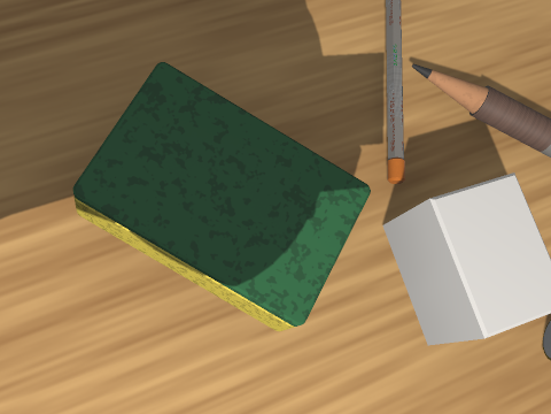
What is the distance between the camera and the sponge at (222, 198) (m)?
0.241 m
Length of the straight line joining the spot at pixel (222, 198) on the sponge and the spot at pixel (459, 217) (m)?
0.087 m
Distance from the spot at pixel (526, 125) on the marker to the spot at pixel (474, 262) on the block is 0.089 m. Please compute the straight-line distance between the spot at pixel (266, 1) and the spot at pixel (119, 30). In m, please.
0.066 m
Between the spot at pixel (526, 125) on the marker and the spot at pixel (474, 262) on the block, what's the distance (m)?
0.089 m
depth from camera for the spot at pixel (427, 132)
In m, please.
0.295 m
